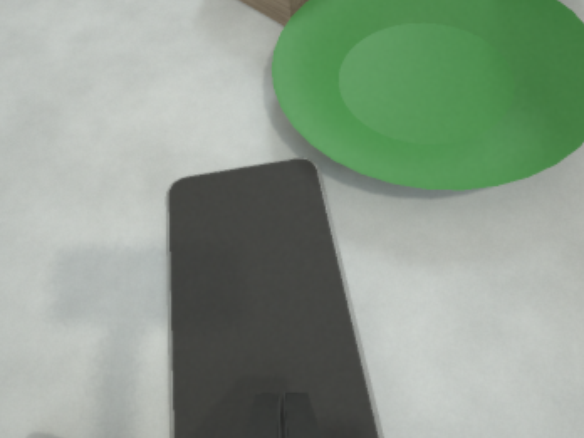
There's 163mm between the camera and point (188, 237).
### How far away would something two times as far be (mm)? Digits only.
326

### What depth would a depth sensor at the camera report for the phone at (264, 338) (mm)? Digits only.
140

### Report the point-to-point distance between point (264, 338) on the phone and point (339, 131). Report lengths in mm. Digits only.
98

